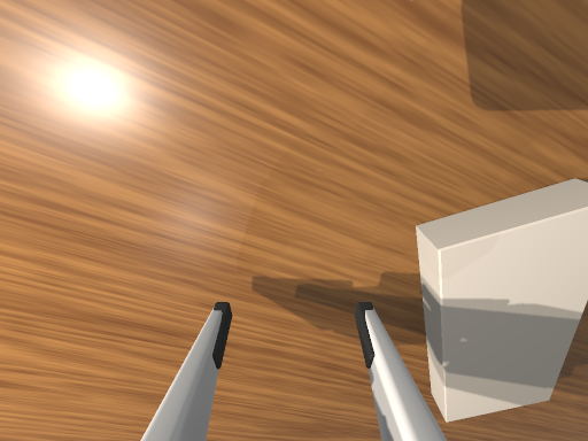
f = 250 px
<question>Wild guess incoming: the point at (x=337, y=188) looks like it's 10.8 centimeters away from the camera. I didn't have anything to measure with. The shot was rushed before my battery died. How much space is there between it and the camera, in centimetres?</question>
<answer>~11.9 centimeters</answer>
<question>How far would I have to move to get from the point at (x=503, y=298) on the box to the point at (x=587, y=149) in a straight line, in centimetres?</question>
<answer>~8 centimeters</answer>
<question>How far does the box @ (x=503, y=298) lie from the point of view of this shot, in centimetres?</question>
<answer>~13.1 centimeters</answer>
